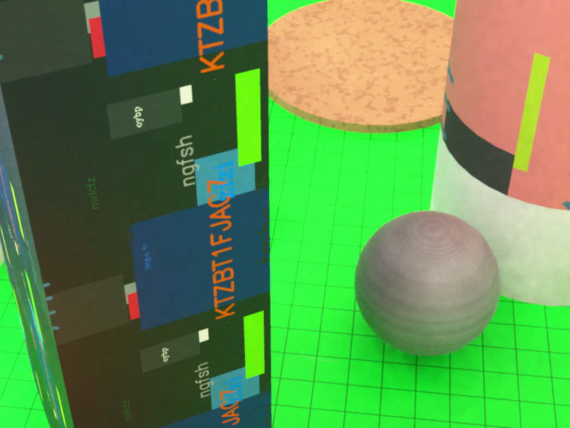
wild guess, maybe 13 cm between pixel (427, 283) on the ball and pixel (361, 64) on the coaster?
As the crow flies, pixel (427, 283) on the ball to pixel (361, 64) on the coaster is 16 cm.
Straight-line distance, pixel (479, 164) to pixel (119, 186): 17 cm.
